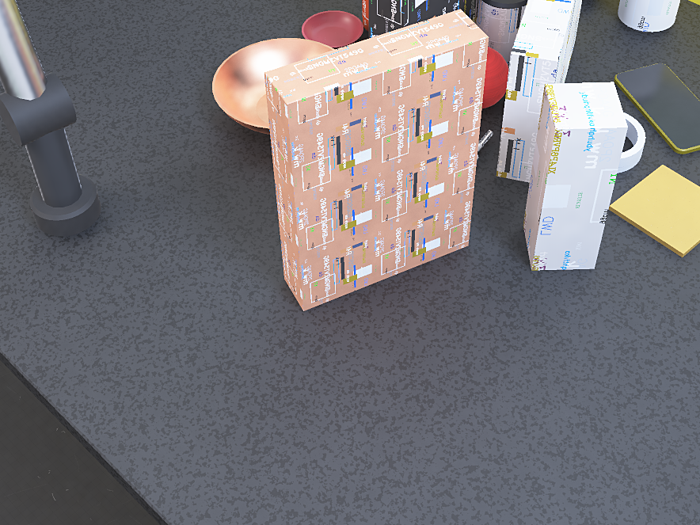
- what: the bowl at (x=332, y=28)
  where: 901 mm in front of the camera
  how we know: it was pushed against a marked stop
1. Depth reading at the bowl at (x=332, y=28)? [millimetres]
901 mm
